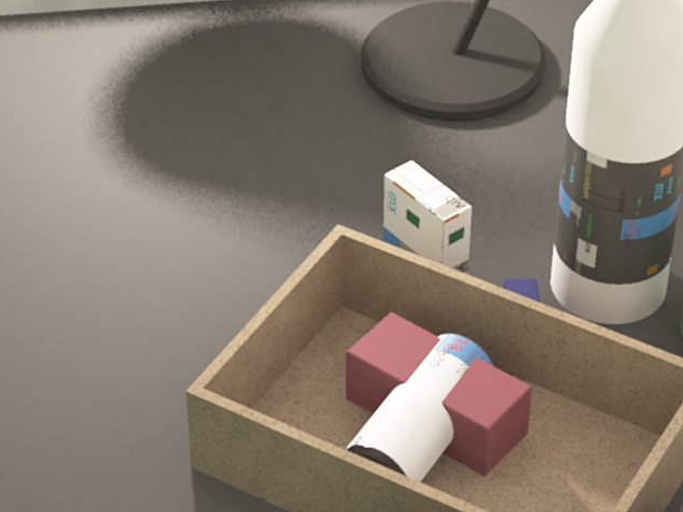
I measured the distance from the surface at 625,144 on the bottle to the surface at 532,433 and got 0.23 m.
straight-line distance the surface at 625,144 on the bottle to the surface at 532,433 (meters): 0.23
